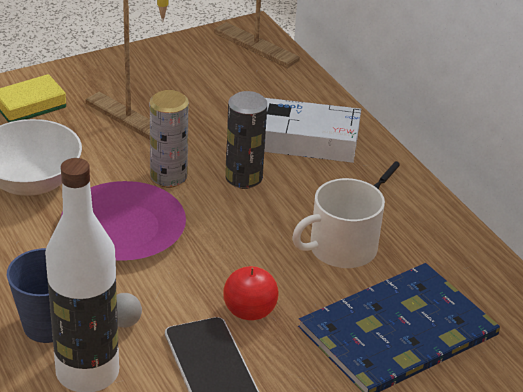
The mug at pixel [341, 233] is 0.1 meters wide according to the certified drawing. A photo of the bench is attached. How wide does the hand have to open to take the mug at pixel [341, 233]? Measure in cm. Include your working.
Real span ≈ 10.0 cm, as given
Answer: 10.0 cm
